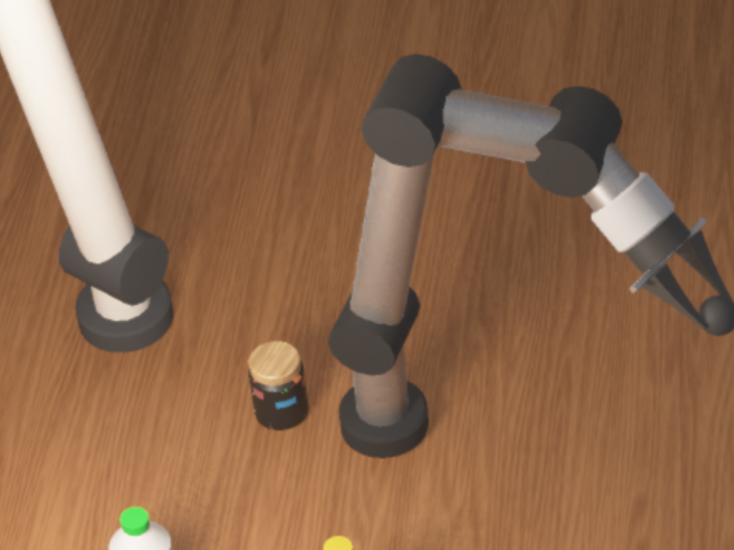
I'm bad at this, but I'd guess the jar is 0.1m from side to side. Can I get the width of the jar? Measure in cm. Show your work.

Depth ≈ 299.9 cm
Edges: (252, 389), (304, 381)
Span in pixels = sqrt((304 - 252)^2 + (389 - 381)^2) = 53 px
Focal length ≈ 2610 px
True span = depth * span in pixels / focal length = 299.9 * 53 / 2610 = 6.1 cm
